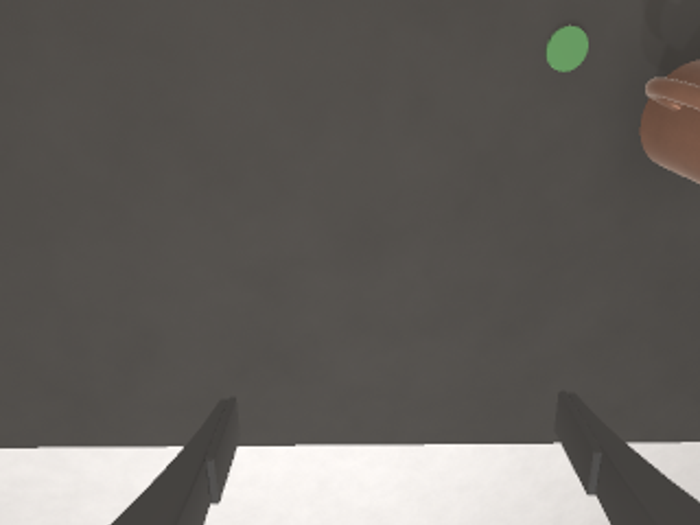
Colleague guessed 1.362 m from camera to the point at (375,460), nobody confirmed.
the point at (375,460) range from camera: 1.533 m
